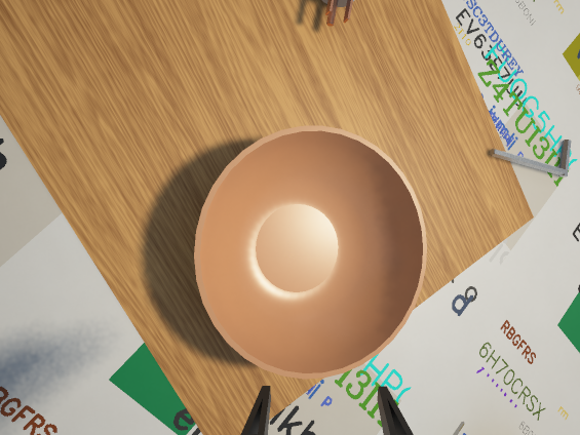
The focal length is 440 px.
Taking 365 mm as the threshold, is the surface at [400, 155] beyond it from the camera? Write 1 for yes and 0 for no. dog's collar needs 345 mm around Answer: 0
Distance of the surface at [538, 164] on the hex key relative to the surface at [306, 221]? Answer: 209 mm
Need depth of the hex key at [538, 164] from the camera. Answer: 352 mm
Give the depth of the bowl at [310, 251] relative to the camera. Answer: 284 mm
